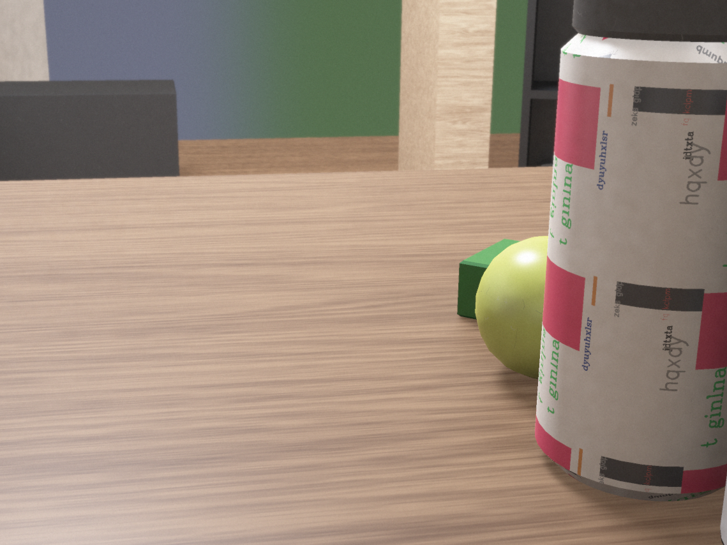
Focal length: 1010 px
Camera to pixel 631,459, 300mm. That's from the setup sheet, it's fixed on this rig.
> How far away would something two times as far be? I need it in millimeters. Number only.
600
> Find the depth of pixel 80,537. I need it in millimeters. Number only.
283
